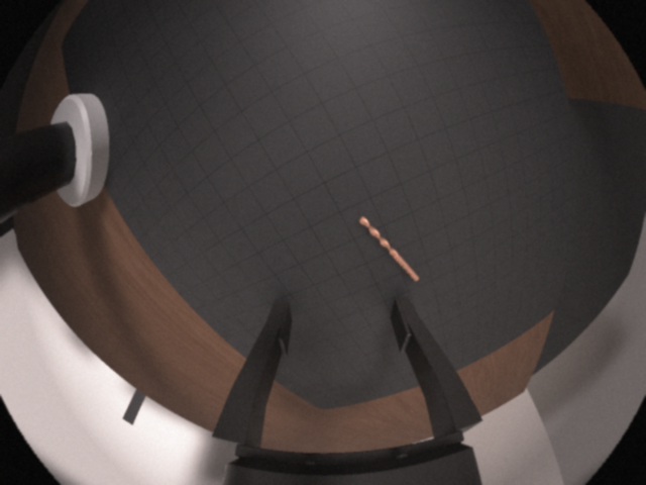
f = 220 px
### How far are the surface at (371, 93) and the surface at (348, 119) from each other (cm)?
~1.8 centimetres.

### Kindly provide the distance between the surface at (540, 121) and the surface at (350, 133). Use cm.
~13.8 centimetres.

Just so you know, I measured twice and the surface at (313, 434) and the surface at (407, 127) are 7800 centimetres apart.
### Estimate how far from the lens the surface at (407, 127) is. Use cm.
~9.5 centimetres.

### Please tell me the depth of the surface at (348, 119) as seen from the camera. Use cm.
~9.5 centimetres.

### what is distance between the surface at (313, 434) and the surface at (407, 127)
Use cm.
That 7800 centimetres doesn't fit this picture. I'd estimate 50.4 centimetres.

